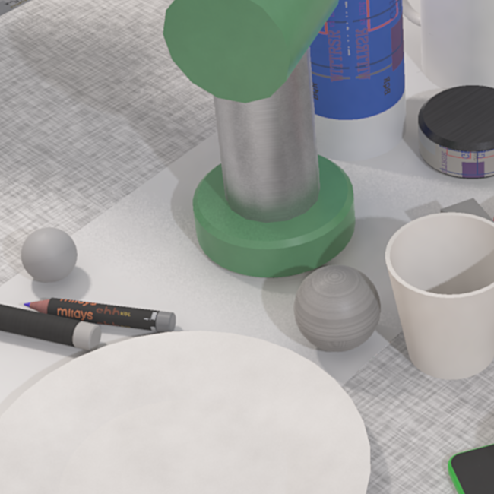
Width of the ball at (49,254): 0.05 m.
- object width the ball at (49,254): 0.05 m
